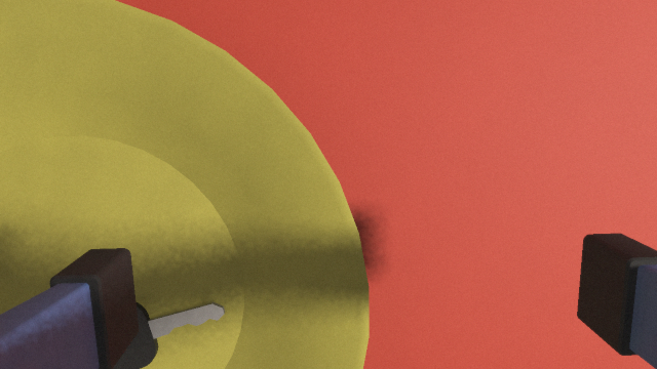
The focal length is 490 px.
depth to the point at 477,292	0.181 metres
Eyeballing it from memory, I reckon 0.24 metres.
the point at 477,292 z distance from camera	0.181 metres
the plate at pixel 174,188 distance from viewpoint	0.169 metres
